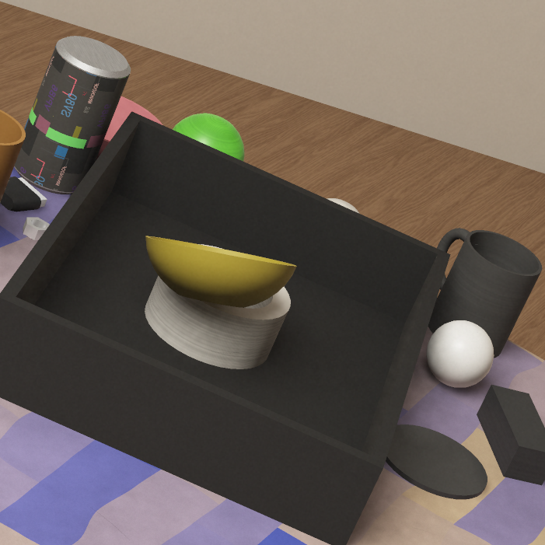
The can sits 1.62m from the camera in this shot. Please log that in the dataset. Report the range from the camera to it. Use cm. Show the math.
Distance ≈ 162.0 cm (from the question)
No estimate is needed, so the answer is 162.0 cm.
